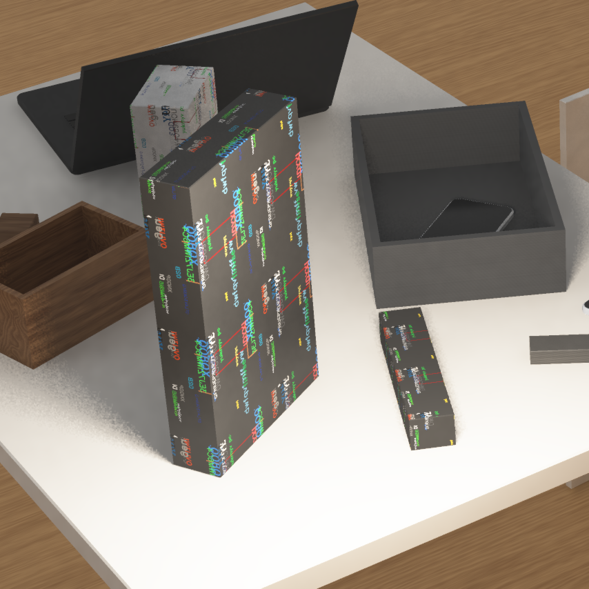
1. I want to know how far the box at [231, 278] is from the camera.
About 2.19 metres
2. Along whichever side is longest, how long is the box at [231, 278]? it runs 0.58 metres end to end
0.58 metres
